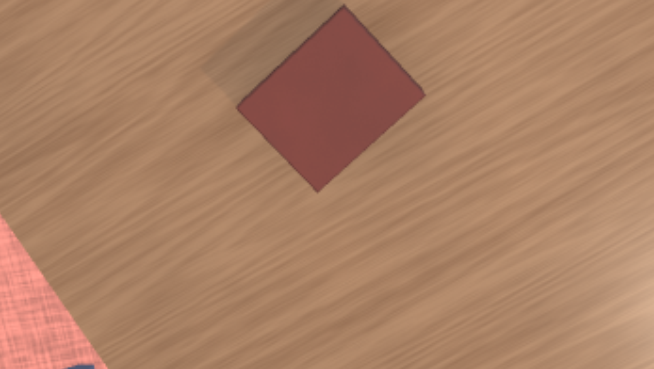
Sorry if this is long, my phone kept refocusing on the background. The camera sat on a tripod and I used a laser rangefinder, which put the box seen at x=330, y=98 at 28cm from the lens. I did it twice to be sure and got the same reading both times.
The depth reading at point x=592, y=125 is 29.9cm.
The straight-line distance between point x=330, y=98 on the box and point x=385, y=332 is 9.9cm.
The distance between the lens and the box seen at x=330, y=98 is 28cm.
